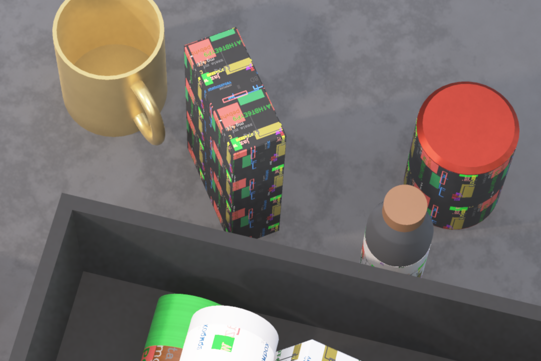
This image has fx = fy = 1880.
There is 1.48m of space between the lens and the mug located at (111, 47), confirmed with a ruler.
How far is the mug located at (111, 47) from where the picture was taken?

1.48m

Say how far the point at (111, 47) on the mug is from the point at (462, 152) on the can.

0.31m

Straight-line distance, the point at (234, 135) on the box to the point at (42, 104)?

0.25m

